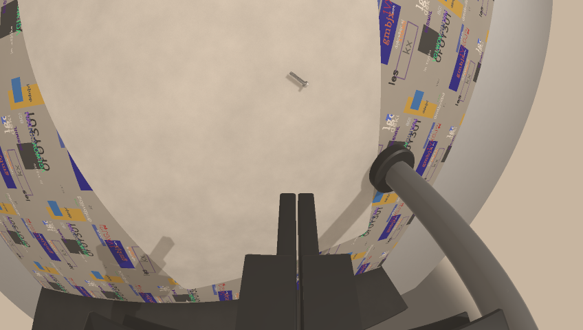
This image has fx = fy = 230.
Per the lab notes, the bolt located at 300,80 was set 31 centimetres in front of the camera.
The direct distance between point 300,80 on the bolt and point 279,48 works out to 5.5 centimetres.
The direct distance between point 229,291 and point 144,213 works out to 37.9 centimetres.
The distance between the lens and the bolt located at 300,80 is 31 centimetres.
